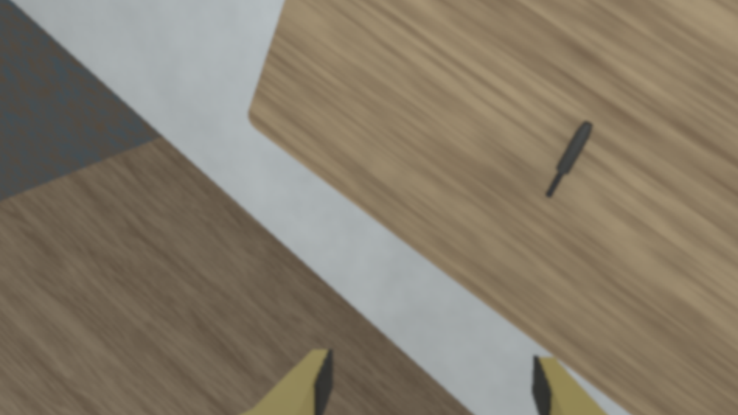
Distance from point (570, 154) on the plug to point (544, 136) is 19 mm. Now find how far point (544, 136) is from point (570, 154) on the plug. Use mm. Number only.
19
